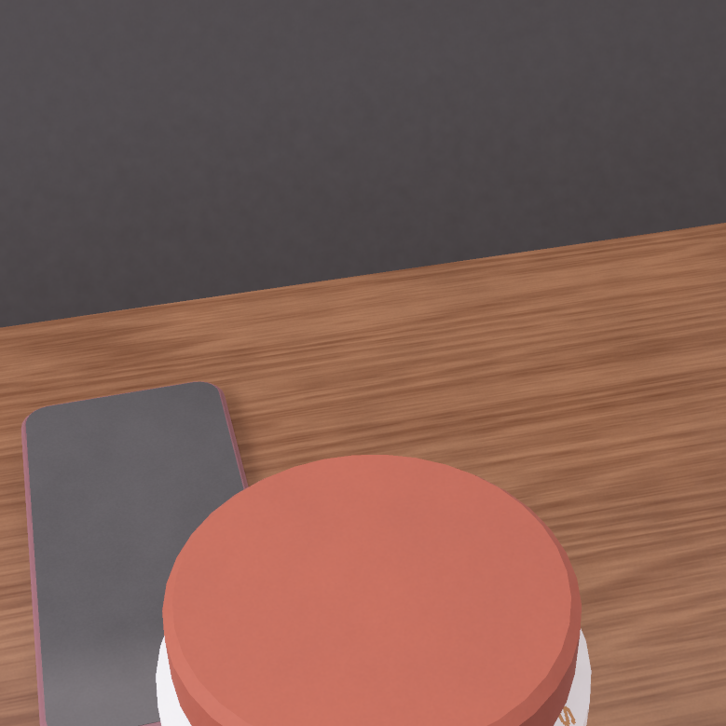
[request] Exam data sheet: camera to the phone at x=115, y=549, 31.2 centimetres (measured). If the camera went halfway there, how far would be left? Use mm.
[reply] 156 mm
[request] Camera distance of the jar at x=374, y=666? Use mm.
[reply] roughly 158 mm
